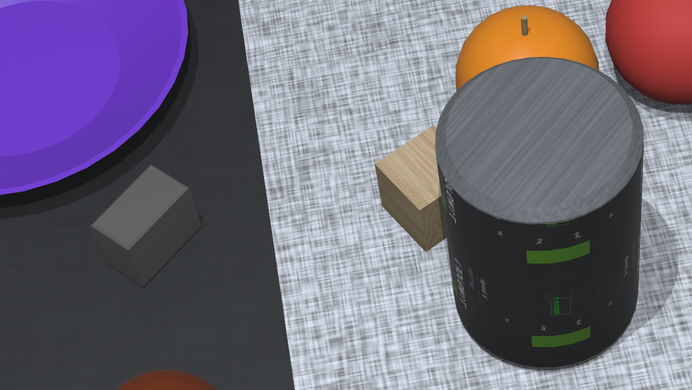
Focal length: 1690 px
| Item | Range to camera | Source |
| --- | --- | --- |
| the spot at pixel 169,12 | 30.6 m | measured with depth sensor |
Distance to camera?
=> 30.6 m can't be right. It looks like about 30.6 in.
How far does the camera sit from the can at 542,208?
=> 22.9 in
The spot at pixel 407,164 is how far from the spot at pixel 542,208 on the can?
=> 4.9 in
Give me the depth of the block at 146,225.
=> 27.4 in
